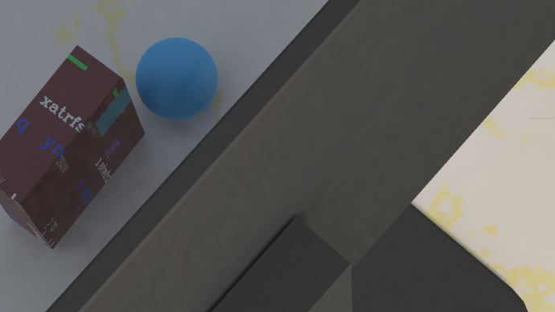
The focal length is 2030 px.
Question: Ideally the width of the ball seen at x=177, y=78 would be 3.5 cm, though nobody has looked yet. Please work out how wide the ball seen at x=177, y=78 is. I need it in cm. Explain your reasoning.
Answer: Depth ≈ 97.0 cm
Edge pixels: (135, 78), (217, 78)
Size in pixels = 217 - 135 = 82 px
Physical size = depth · size in pixels / focal length = 97.0 · 82 / 2030 = 3.9 cm
